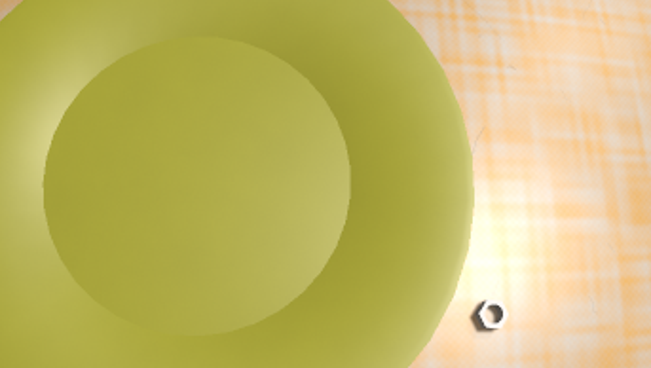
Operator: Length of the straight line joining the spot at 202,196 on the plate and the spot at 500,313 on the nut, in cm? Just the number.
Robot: 11
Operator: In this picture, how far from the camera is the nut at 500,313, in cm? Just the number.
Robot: 21
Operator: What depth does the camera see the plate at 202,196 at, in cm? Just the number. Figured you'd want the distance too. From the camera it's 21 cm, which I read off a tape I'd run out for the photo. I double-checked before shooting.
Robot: 21
